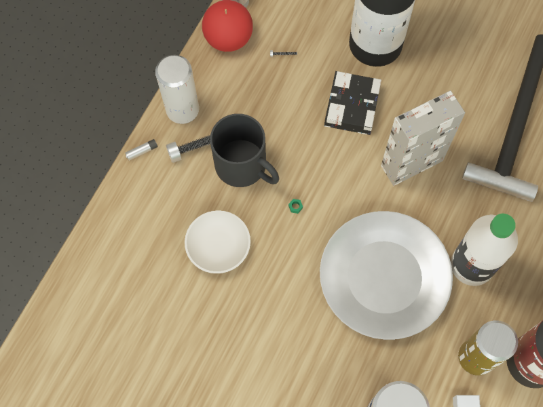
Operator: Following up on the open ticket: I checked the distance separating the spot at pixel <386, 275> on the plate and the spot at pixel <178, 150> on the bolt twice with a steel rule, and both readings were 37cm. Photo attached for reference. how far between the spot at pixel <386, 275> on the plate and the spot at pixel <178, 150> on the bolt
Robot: 37cm
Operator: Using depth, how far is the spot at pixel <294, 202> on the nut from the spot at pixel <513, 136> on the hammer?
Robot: 36cm
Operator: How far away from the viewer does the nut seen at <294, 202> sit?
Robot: 134cm
